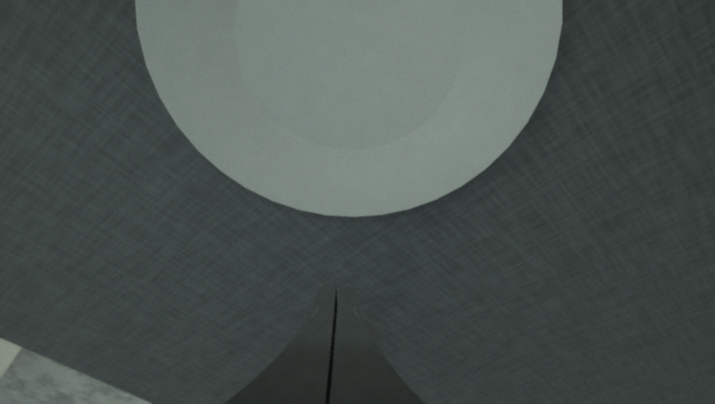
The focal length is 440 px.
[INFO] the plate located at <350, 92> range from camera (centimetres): 31.4
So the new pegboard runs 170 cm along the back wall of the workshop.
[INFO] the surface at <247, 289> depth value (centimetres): 46
